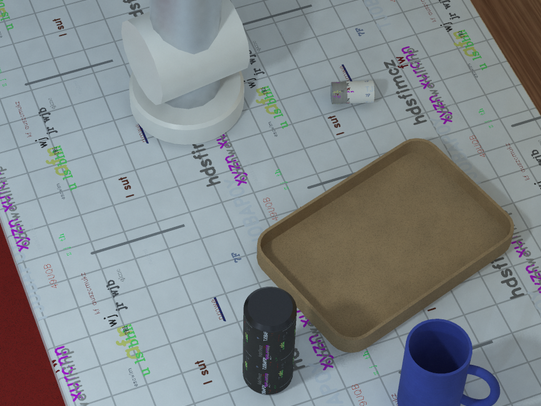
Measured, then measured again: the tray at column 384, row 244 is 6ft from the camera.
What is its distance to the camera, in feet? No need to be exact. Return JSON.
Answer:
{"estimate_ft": 6}
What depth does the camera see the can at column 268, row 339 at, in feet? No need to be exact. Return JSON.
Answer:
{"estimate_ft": 5}
